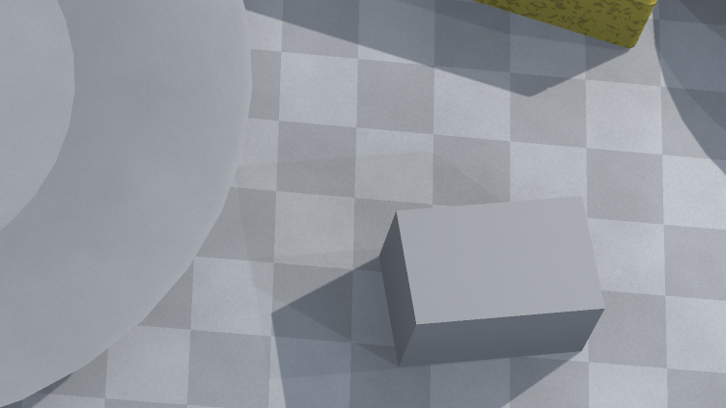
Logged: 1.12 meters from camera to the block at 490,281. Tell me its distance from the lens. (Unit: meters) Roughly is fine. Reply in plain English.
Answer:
The camera is 1.12 meters from the block at 490,281.
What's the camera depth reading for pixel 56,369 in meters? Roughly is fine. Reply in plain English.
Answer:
That's 1.1 meters.
